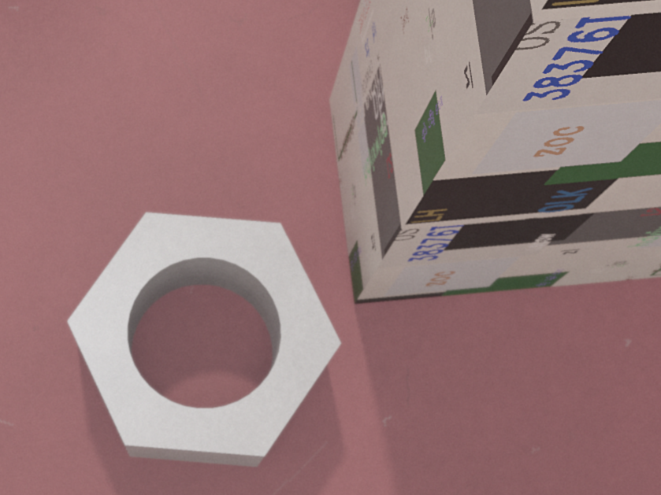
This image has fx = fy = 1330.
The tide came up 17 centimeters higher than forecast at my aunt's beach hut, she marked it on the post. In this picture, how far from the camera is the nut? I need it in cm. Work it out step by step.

Actual size ≈ 3.8 cm
Endpoints: (104, 271), (299, 404)
Size in pixels = sqrt((299 - 104)^2 + (404 - 271)^2) = 236 px
Depth = focal length * actual size / size in pixels = 1330 * 3.8 / 236 = 21.4 cm
